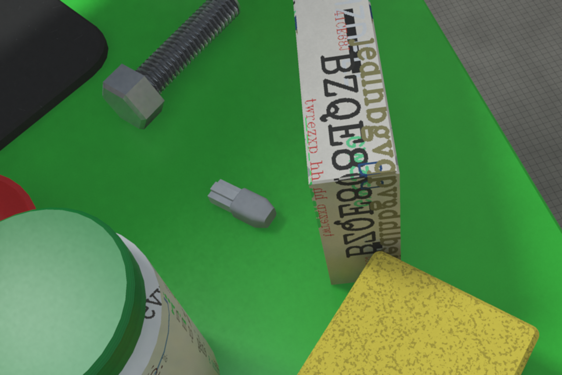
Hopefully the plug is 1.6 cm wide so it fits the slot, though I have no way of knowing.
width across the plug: 1.5 cm
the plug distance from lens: 34.2 cm
